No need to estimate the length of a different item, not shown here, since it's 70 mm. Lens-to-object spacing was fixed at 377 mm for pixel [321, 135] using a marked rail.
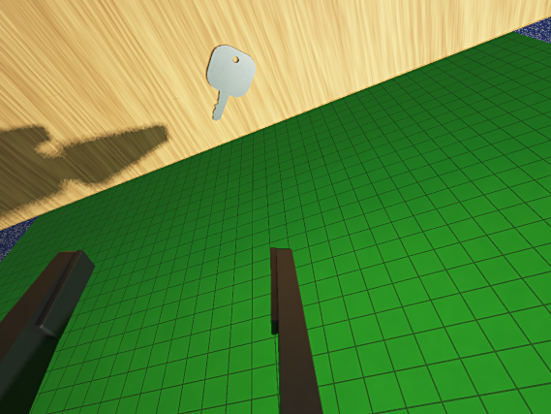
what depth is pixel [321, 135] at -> 377 mm
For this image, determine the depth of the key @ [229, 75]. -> Around 186 mm
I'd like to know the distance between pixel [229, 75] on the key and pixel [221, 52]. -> Around 13 mm
